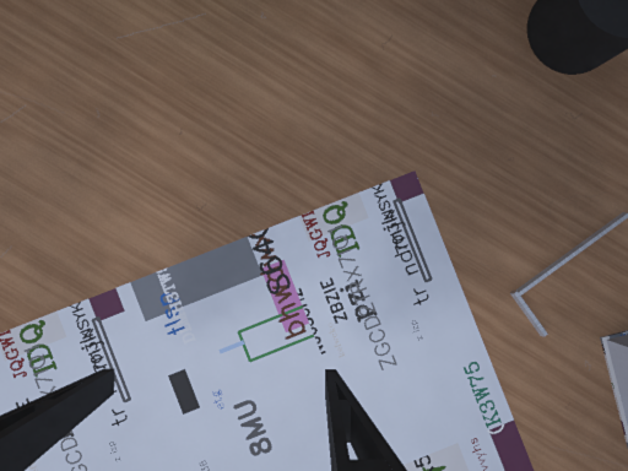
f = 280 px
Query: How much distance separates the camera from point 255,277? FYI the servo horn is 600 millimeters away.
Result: approximately 142 millimeters
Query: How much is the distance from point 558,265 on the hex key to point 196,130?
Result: approximately 194 millimeters
